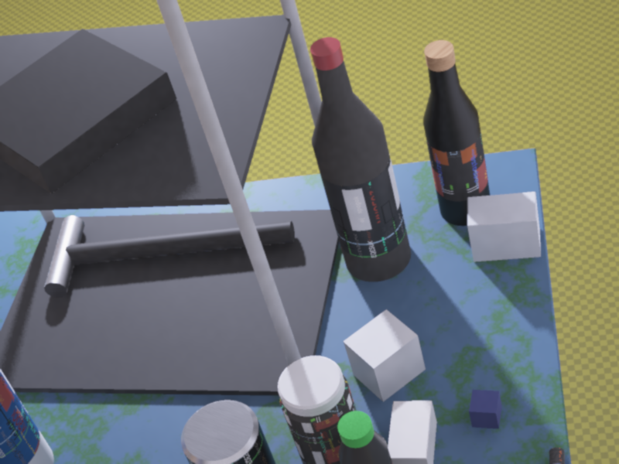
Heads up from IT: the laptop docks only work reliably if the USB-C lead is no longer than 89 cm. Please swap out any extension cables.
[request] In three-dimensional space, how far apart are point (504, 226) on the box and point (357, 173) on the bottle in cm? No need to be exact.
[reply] 18 cm
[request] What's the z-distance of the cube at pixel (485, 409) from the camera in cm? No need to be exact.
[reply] 117 cm
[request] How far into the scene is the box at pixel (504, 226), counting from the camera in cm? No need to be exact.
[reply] 129 cm
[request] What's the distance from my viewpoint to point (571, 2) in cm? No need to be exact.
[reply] 264 cm
